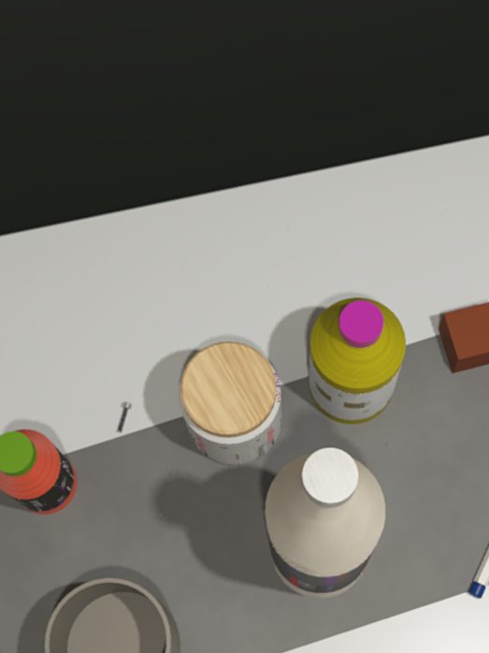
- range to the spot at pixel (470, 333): 93.6 cm
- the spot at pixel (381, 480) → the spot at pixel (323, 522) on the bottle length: 25.3 cm
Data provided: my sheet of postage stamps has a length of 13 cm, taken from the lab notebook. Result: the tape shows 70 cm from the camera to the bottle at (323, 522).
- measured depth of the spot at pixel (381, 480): 94.6 cm
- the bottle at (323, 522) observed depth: 70 cm
